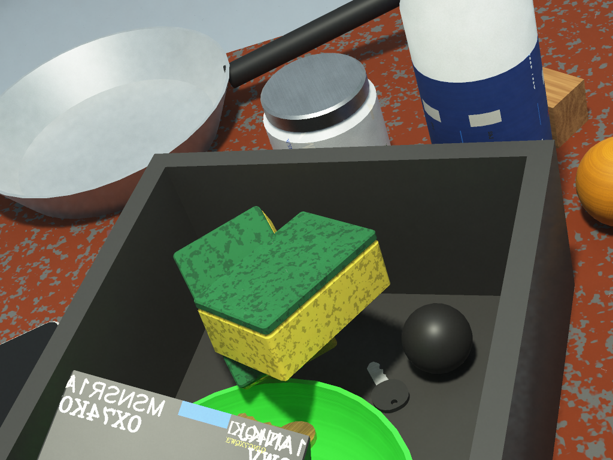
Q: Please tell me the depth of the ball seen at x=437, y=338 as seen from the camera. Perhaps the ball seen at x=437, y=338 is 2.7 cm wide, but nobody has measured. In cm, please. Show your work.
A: Actual size ≈ 4.2 cm
Endpoints: (401, 338), (472, 338)
Size in pixels = 472 − 401 = 71 px
Focal length ≈ 1030 px
Depth = focal length × actual size ÷ size in pixels = 1030 × 4.2 ÷ 71 = 60.9 cm
